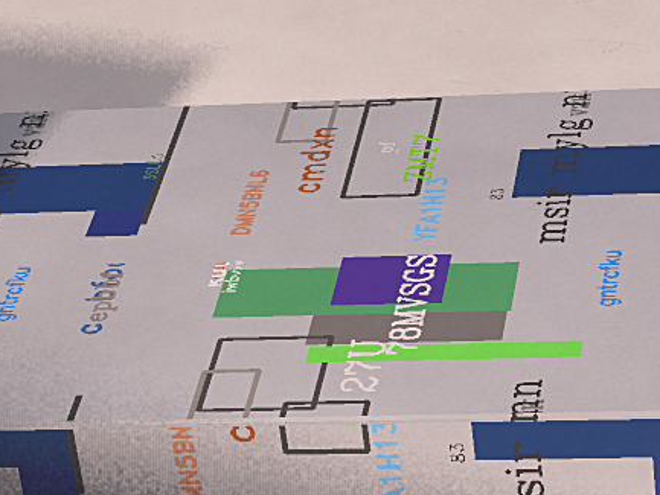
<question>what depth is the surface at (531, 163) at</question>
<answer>approximately 642mm</answer>
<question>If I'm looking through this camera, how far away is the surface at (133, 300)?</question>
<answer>approximately 613mm</answer>
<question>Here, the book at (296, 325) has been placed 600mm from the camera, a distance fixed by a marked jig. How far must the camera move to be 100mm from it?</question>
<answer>500mm</answer>
